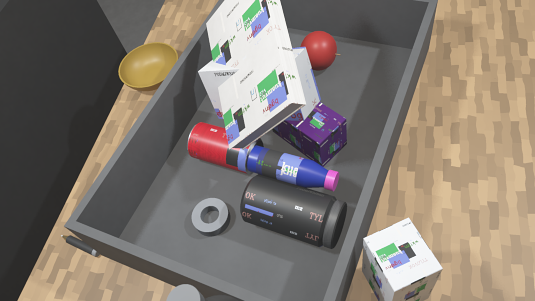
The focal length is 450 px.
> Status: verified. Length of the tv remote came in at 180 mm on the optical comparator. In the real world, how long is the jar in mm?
157 mm
